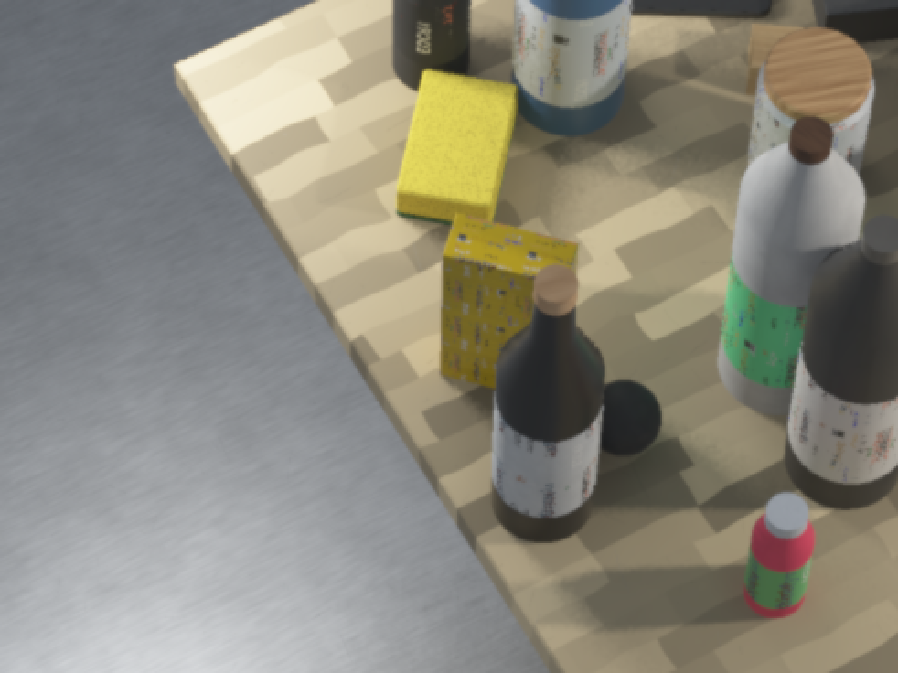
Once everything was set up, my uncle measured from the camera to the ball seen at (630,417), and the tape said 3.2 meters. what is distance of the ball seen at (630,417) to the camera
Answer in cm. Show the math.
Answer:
Distance = 320.0 cm (as stated)
Answer: 320.0 cm
